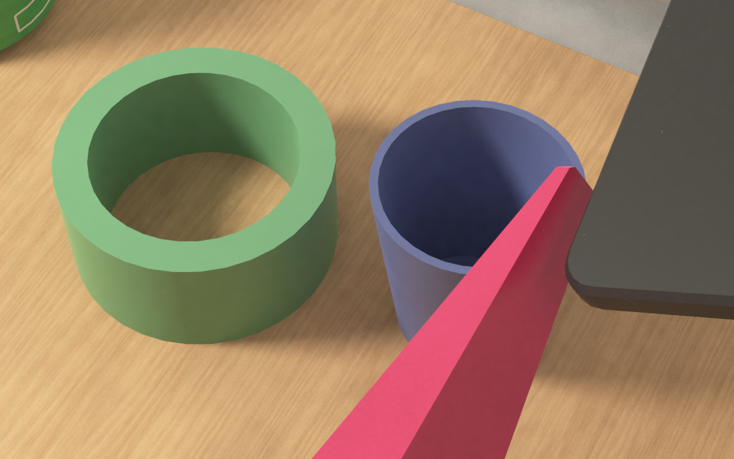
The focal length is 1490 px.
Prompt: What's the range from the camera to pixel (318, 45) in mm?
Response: 625 millimeters, roughly.

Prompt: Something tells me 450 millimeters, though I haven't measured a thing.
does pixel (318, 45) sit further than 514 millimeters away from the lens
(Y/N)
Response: Y

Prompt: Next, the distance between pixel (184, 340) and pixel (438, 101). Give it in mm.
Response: I'd say 149 millimeters.

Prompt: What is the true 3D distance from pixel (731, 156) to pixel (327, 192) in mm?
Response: Estimated: 238 millimeters.

